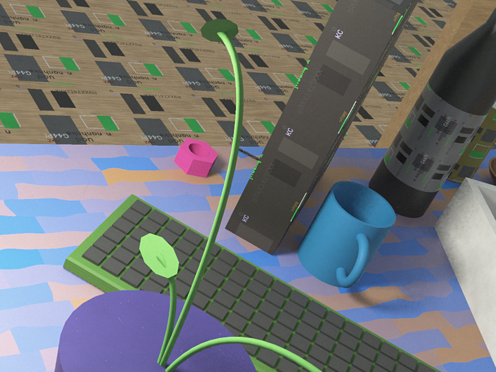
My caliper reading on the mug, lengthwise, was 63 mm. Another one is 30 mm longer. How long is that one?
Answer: 93 mm
